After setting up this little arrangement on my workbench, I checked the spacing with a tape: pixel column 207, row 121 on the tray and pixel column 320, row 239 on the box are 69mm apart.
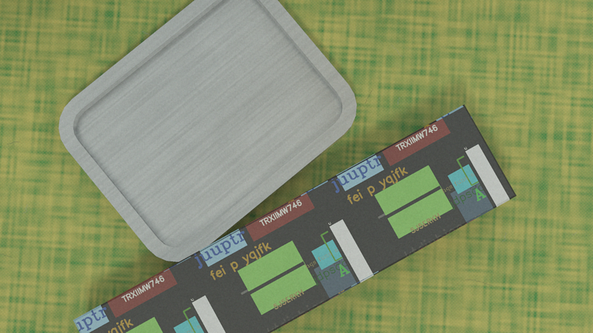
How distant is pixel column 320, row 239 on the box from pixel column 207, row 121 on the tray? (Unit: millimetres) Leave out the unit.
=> 69
